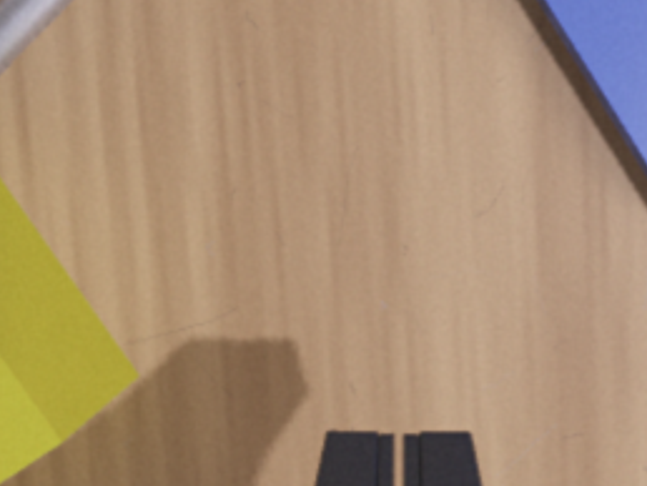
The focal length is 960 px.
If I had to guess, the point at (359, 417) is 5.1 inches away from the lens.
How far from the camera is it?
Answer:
Approximately 6.7 inches
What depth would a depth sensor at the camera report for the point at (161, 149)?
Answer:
Approximately 6.6 inches
